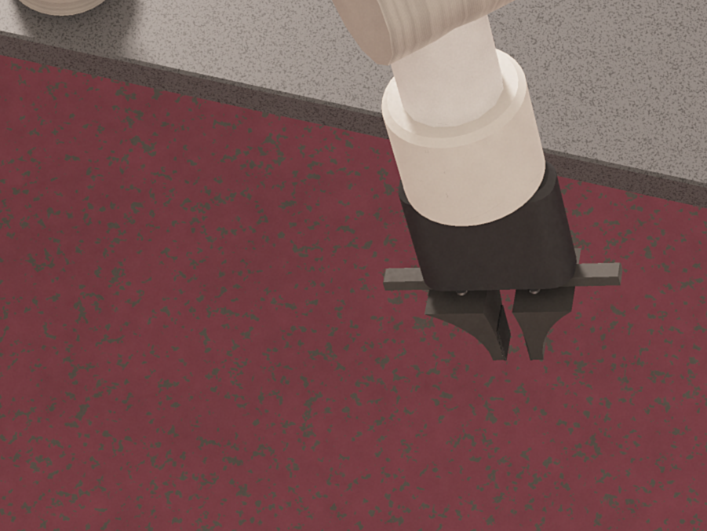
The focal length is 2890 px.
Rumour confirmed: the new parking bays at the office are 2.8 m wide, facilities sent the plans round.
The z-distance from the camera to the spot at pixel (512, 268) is 1.3 m.
